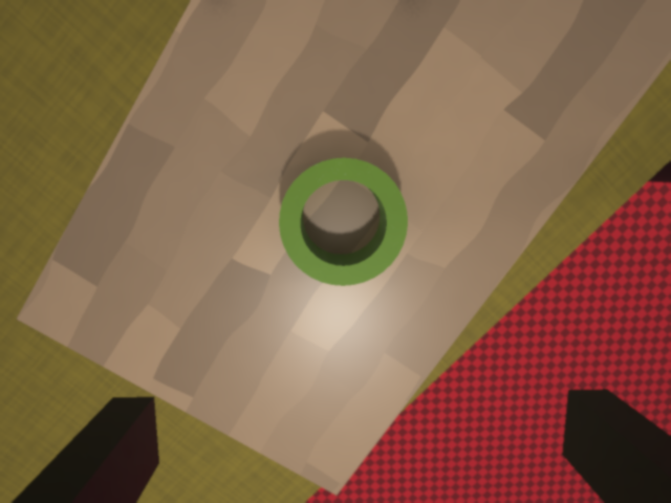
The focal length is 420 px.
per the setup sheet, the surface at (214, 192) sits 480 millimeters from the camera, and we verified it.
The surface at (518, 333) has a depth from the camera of 1572 millimeters.
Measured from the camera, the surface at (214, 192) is 480 millimeters away.
